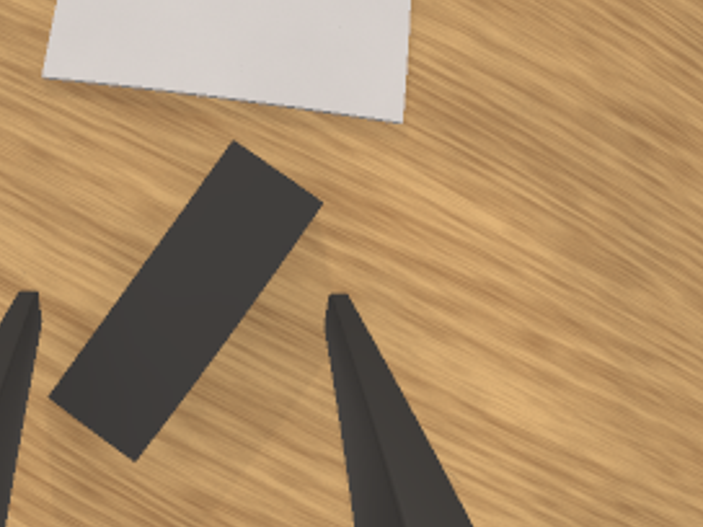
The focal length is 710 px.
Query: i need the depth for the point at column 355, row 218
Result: Close to 6.6in.
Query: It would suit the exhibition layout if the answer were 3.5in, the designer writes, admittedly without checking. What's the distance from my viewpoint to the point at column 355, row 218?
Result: The camera is 6.6in from the point at column 355, row 218.
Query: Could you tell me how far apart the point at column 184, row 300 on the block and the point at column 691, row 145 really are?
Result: Around 5.7in.
